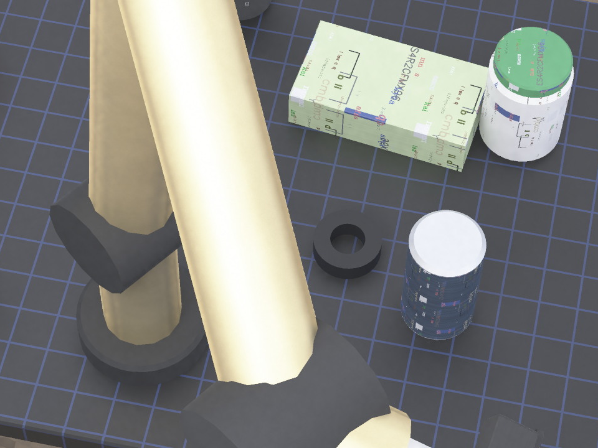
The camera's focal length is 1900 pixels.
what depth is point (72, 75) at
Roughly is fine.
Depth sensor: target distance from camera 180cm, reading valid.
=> 180cm.
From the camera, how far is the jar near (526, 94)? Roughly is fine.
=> 167cm.
